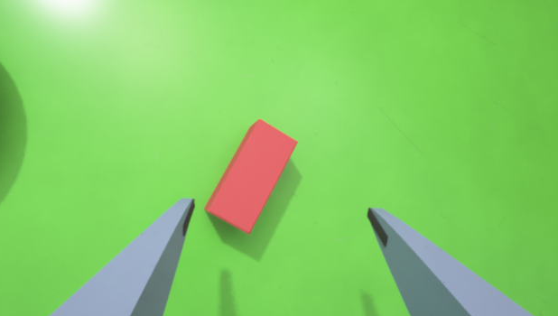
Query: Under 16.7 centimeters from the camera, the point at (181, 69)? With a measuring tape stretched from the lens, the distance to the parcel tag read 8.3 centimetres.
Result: No.
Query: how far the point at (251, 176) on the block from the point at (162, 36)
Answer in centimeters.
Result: 10.9 centimeters.
